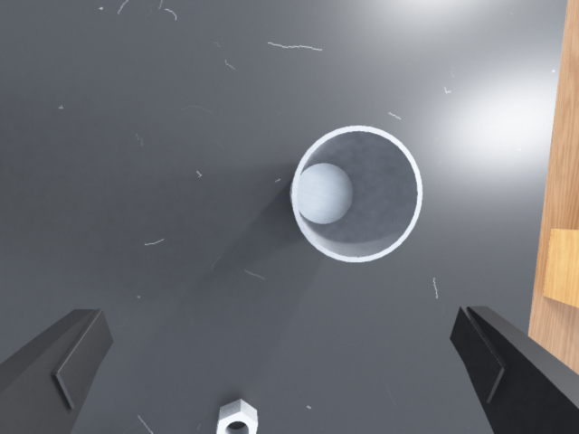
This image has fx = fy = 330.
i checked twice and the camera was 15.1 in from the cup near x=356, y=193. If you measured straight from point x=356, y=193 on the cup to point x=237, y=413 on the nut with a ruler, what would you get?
About 11.4 in.
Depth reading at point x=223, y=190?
About 14.7 in.
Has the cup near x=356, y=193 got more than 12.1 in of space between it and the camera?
Yes.
